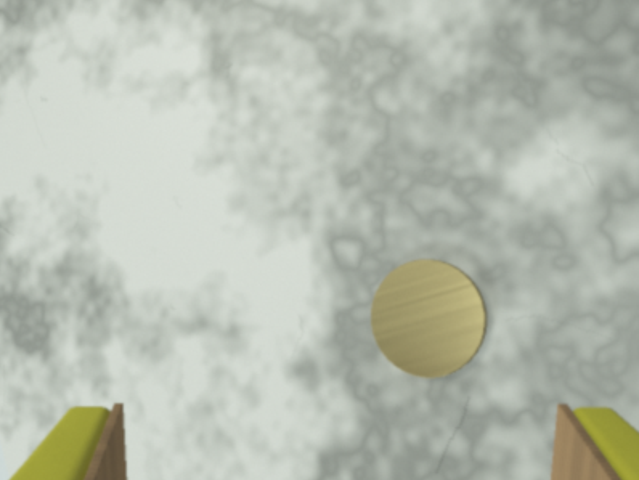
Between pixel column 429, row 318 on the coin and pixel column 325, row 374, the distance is 27 millimeters.
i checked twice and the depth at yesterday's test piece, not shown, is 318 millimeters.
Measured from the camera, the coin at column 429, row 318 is 174 millimeters away.
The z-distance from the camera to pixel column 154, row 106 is 207 millimeters.
